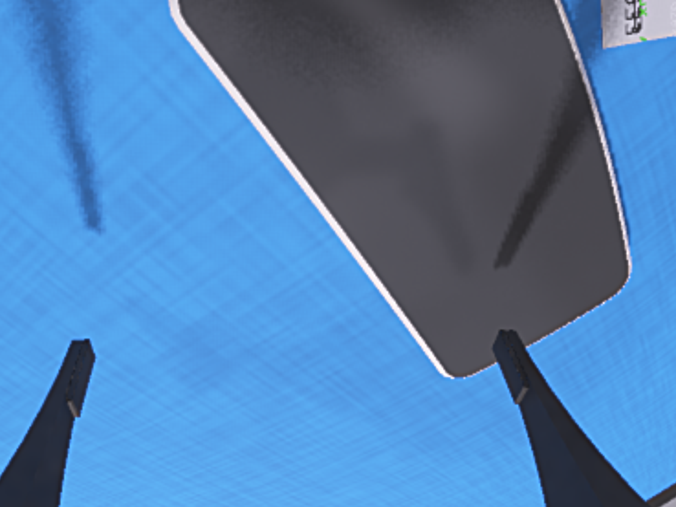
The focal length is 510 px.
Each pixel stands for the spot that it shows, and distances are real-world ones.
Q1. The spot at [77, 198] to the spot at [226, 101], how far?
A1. 47mm

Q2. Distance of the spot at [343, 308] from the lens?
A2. 152mm

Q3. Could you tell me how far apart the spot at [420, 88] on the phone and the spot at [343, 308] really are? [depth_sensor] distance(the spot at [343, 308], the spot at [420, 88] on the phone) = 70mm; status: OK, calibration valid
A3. 70mm

